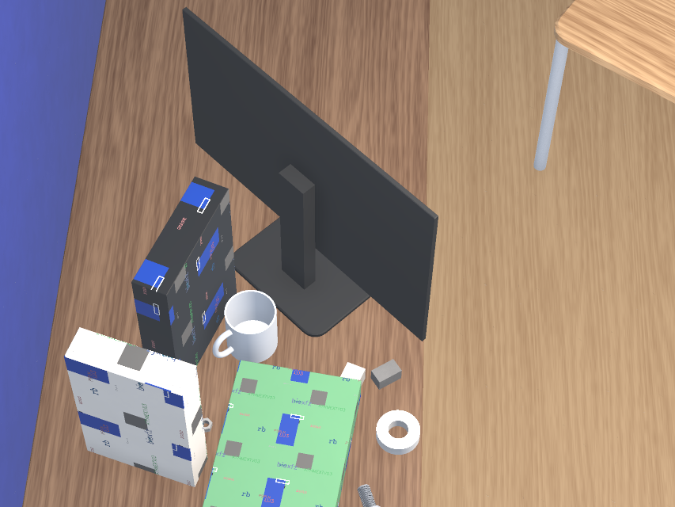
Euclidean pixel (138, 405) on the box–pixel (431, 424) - 3.6ft
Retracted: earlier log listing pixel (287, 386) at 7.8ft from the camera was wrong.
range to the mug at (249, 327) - 8.9ft
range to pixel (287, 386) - 8.5ft
